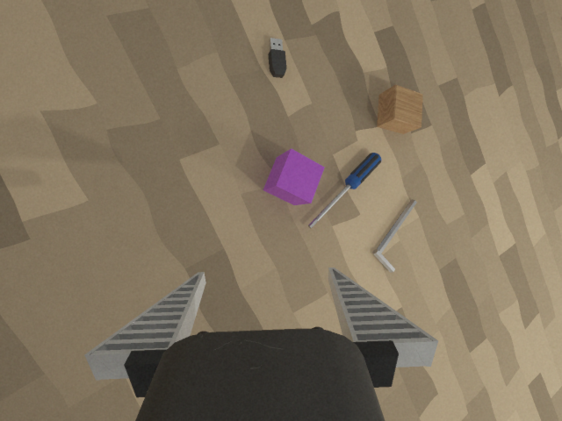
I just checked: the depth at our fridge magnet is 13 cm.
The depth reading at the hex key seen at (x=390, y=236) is 30.4 cm.
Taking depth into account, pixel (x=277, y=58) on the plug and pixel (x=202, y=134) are 10.1 cm apart.
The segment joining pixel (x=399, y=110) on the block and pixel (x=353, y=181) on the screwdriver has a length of 9.2 cm.
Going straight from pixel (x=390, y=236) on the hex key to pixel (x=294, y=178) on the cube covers 14.1 cm.
